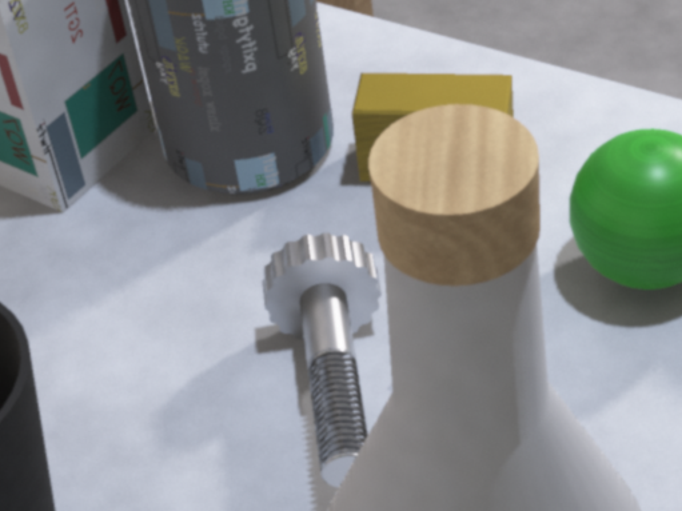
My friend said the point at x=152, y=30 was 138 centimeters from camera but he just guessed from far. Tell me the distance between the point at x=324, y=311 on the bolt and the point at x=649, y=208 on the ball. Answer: approx. 13 centimeters
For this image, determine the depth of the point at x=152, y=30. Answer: approx. 69 centimeters
